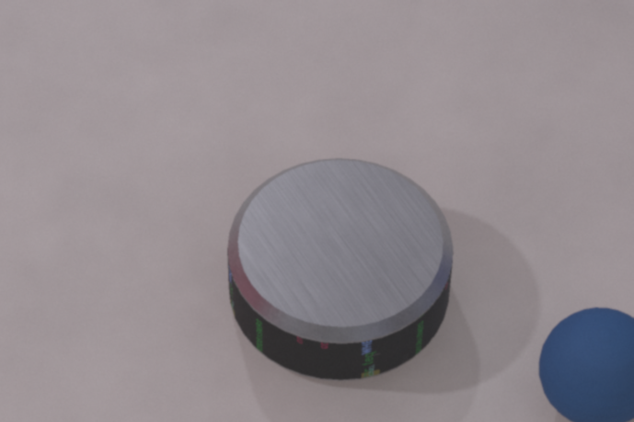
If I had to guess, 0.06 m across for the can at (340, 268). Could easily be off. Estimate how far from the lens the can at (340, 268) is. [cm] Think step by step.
Real size ≈ 8.4 cm
Edge pixels: (227, 261), (450, 277)
Apparent size = √((450 - 227)² + (277 - 261)²) = 224 px
Focal length ≈ 2420 px
Depth = focal length × real size / apparent size = 2420 × 8.4 / 224 = 90.8 cm
